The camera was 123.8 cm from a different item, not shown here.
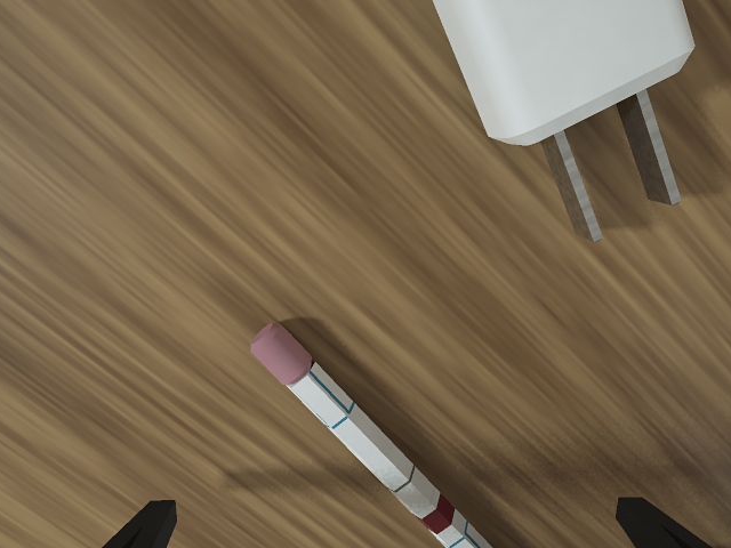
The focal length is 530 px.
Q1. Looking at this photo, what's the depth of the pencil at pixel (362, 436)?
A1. 9.4 cm

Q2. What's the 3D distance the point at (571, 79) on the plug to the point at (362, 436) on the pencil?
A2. 6.6 cm

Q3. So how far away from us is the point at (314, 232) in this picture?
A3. 9 cm

